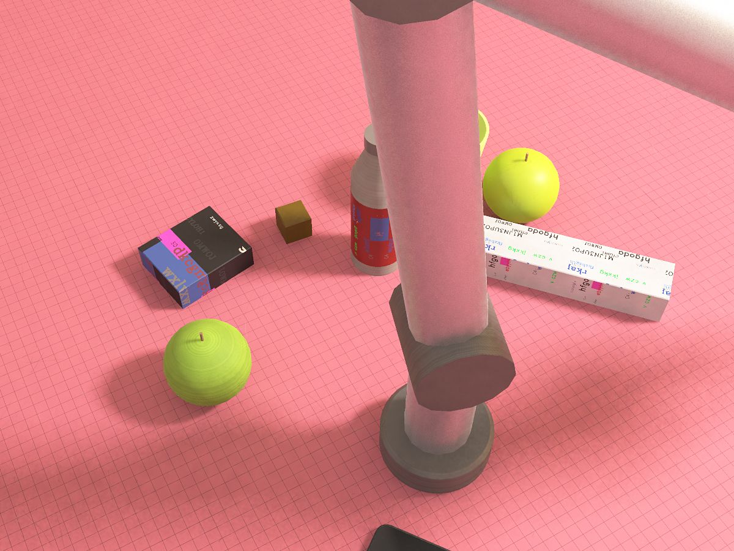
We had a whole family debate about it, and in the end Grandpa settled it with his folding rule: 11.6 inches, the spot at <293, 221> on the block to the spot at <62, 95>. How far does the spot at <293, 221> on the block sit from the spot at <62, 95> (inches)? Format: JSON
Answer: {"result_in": 11.6}
